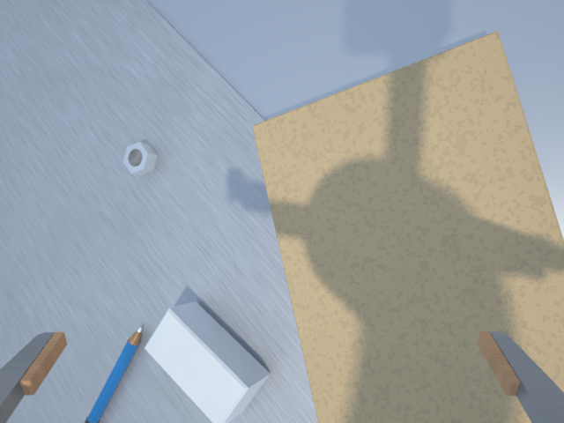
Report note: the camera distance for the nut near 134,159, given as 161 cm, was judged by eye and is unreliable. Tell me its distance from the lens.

30.9 cm.

